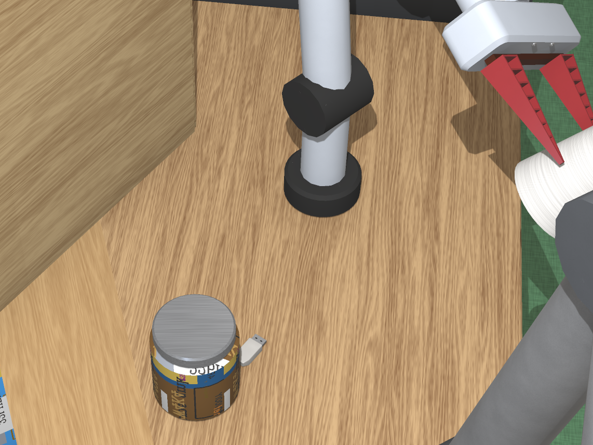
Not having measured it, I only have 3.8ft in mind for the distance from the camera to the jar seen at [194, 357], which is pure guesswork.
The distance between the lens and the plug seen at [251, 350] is 4.7ft.
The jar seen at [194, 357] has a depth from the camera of 4.3ft.
